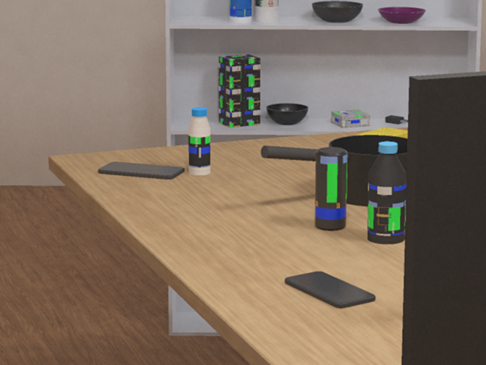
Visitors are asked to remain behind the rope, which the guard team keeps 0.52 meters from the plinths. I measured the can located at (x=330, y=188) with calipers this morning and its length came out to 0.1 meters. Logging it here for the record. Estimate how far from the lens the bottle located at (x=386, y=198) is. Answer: 1.7 meters.
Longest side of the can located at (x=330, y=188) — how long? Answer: 0.1 meters.
